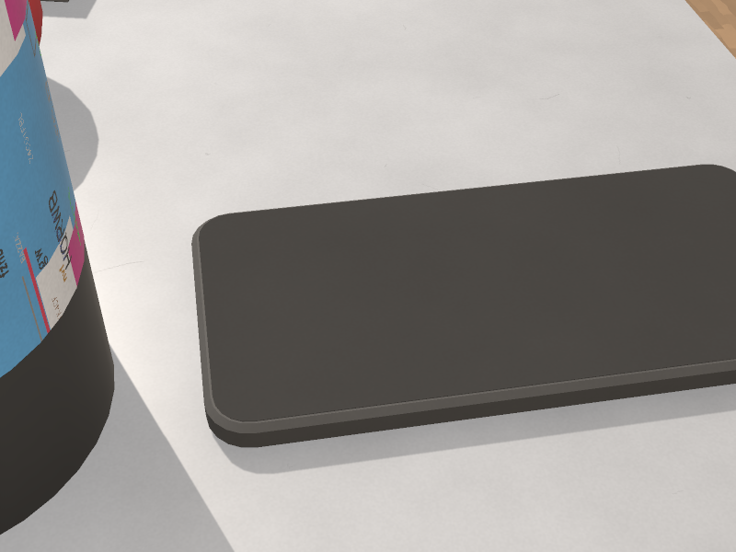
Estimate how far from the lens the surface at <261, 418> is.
8.8 inches.
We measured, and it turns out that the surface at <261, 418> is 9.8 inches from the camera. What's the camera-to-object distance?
9.8 inches.
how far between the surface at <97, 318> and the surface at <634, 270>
5.7 inches.
